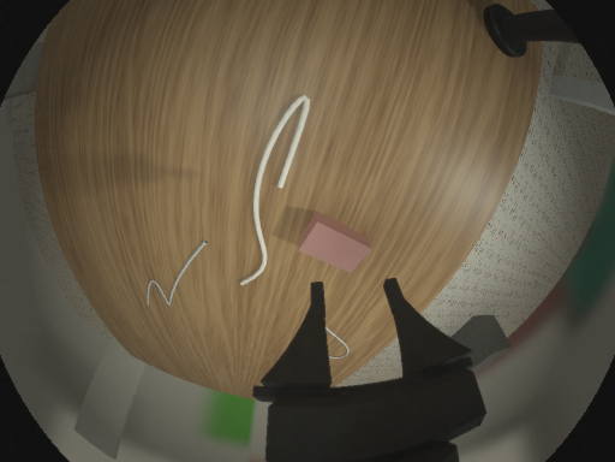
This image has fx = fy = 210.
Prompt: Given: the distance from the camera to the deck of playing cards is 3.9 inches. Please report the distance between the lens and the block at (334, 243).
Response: Approximately 10 inches.

